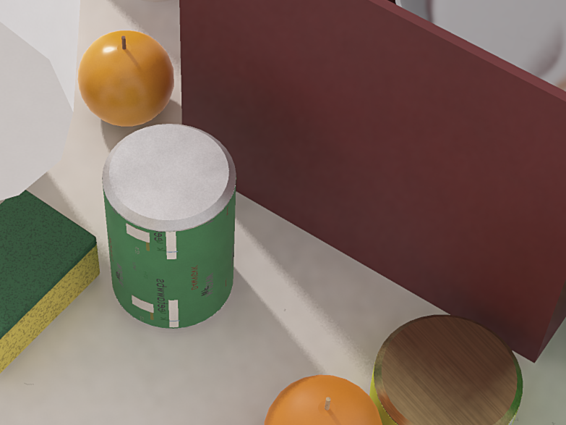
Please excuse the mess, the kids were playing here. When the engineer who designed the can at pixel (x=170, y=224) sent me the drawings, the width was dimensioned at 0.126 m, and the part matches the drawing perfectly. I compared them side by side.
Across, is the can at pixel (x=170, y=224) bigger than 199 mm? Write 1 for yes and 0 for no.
0
